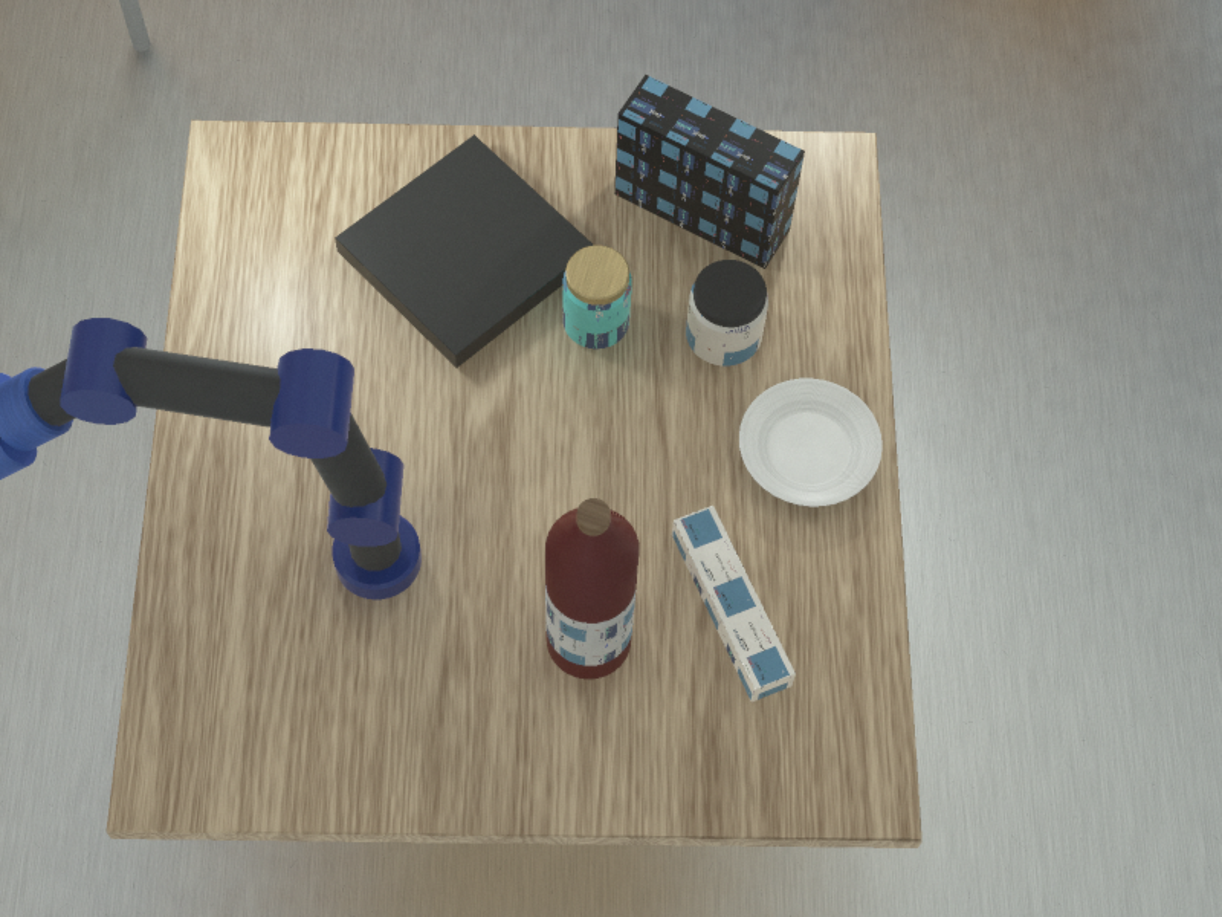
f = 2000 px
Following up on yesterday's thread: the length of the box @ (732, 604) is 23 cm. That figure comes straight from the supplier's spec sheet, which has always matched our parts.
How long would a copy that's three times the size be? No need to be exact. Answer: 69 cm.
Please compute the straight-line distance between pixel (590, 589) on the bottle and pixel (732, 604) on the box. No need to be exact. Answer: About 28 cm.
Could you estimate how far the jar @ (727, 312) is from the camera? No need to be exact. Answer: About 236 cm.
